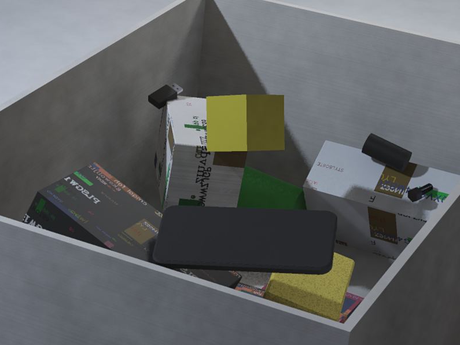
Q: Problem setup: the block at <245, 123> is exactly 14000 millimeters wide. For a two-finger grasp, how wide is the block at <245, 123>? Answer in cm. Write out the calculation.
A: 14000 millimeters can't be right, so I'll go by the picture.
Depth ~ 133.1 cm
Endpoints: (244, 94), (245, 150)
Apparent size = sqrt((245 - 244)**2 + (150 - 94)**2) = 56 px
Focal length ~ 1440 px
Real size = depth * apparent size / focal length = 133.1 * 56 / 1440 = 5.2 cm
